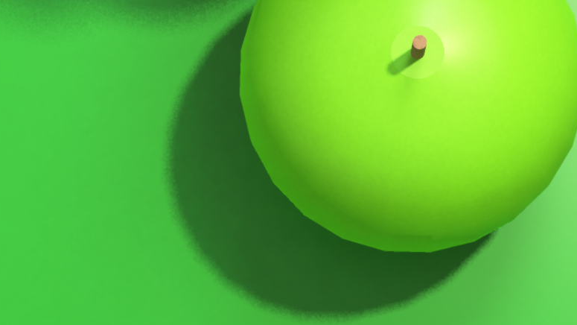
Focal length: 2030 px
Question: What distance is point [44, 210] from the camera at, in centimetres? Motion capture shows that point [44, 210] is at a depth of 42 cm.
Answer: 42 cm

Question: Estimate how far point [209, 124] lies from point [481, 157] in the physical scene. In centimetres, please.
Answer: 7.7 cm

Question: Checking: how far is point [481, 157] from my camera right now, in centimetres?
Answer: 36.3 cm

